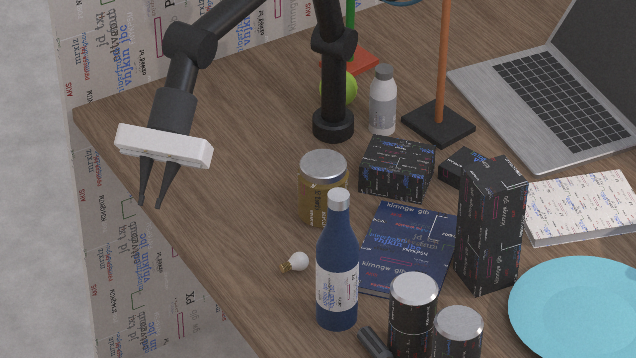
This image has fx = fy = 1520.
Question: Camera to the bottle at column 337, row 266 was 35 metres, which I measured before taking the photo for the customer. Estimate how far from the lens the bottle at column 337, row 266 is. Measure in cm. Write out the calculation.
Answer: 35 metres can't be right, so I'll go by the picture.
Physical size: about 5.9 cm
Endpoints: (316, 259), (358, 259)
Size in pixels = 358 - 316 = 42 px
Depth = focal length * physical size / size in pixels = 1520 * 5.9 / 42 = 213.5 cm
